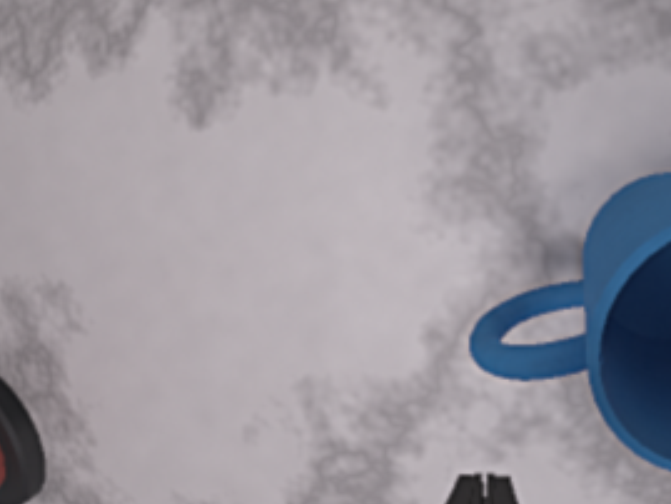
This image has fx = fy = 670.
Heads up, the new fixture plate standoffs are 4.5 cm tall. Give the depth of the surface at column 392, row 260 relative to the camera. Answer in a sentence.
Measured from the camera, the surface at column 392, row 260 is 27.5 cm away.
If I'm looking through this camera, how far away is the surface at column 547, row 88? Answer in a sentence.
The surface at column 547, row 88 sits 24 cm from the camera.
